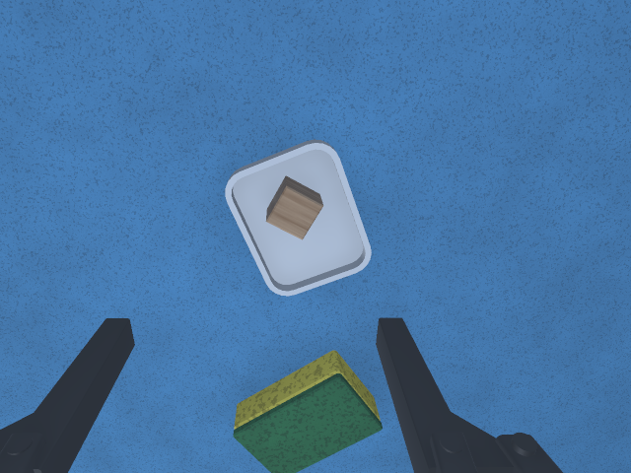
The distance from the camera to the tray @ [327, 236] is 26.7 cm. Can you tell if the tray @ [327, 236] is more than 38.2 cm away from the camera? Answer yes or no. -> no
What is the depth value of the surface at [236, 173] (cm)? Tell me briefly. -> 23.7 cm.
